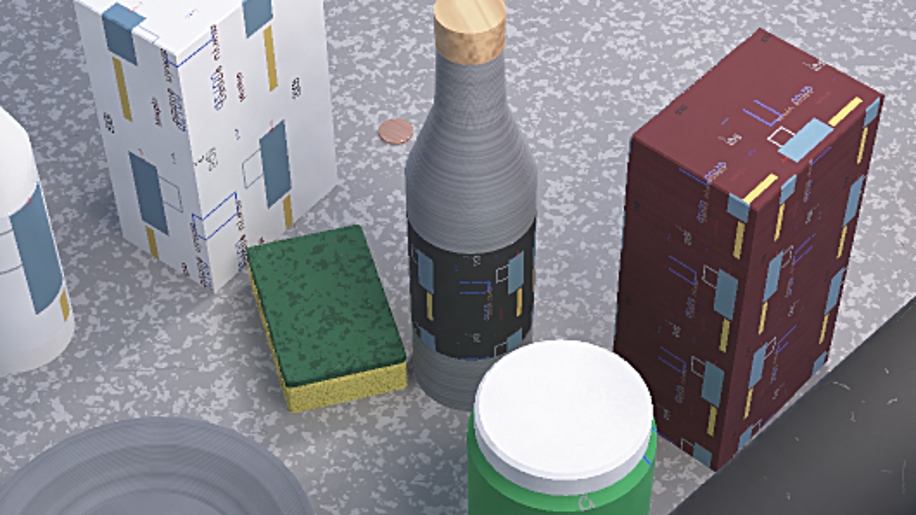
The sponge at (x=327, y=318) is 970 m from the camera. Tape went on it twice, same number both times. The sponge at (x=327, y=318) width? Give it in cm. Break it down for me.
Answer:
970 m can't be right, so I'll go by the picture.
Depth ≈ 97.1 cm
Endpoints: (266, 335), (385, 300)
Size in pixels = √((385 - 266)² + (335 - 300)²) = 124 px
Focal length ≈ 1950 px
Real size = depth · size in pixels / focal length = 97.1 · 124 / 1950 = 6.2 cm
